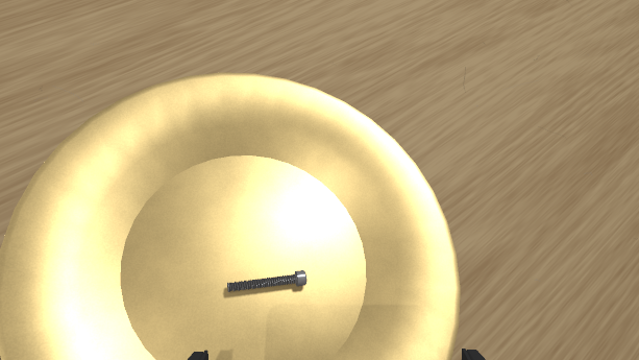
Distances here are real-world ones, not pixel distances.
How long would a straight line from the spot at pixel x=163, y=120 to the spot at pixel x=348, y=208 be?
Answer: 11.5 centimeters.
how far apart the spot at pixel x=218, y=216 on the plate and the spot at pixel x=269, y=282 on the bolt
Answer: 4.5 centimeters.
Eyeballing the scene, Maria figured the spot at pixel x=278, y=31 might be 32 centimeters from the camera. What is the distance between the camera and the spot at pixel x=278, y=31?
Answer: 32.1 centimeters.
